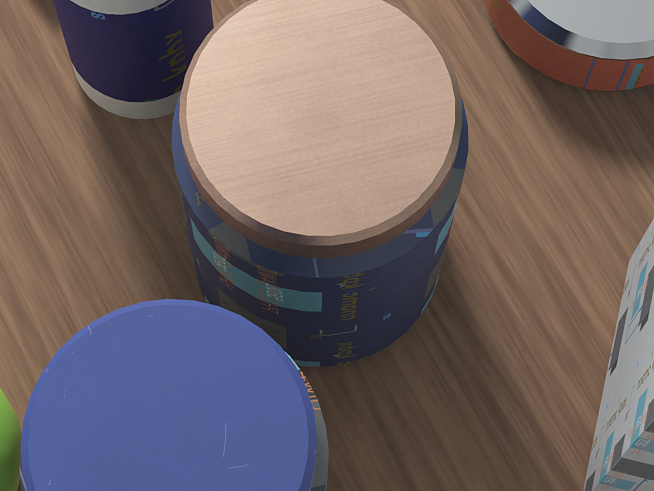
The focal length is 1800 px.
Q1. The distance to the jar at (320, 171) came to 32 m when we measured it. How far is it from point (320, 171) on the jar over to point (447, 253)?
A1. 0.133 m

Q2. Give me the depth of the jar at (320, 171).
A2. It looks closer to 0.474 m, so I'd double-check that 32 m.

